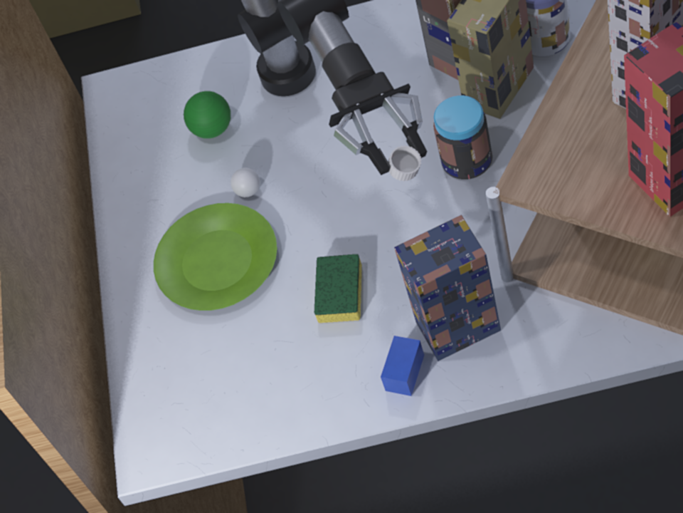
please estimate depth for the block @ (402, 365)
Seen from the camera, the block @ (402, 365) lies at a depth of 1.73 meters.
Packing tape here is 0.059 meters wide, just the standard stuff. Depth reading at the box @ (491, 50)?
The depth of the box @ (491, 50) is 1.84 meters.
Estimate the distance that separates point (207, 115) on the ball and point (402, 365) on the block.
The distance from point (207, 115) on the ball to point (402, 365) on the block is 0.48 meters.
